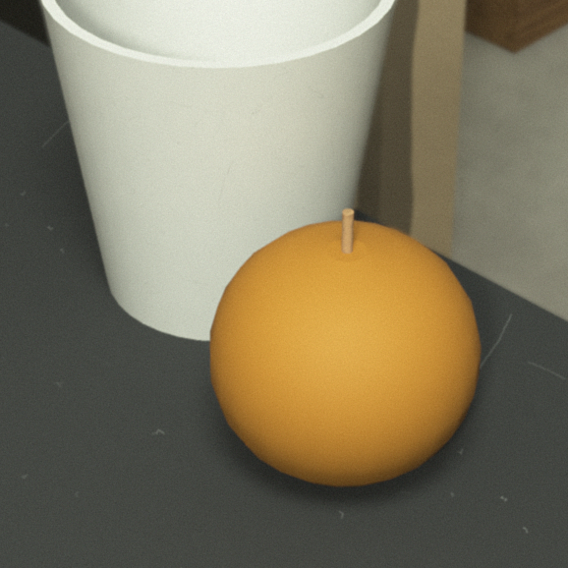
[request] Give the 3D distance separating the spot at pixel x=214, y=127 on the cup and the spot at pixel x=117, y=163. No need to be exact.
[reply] ~3 centimeters
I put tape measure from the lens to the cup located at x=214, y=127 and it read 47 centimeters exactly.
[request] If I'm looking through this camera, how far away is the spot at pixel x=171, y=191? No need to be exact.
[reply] The camera is 48 centimeters from the spot at pixel x=171, y=191.
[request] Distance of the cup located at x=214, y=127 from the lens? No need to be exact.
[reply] The answer is 47 centimeters.
